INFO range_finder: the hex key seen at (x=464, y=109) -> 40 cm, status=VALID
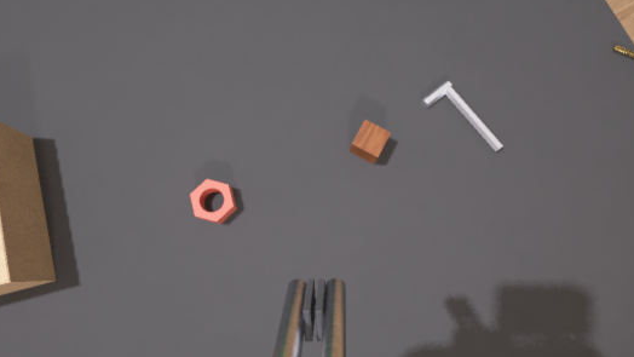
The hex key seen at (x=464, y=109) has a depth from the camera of 40 cm.
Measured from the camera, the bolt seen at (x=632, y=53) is 42 cm away.
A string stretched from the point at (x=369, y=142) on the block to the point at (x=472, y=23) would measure 17 cm.
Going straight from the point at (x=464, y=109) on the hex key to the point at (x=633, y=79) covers 18 cm.
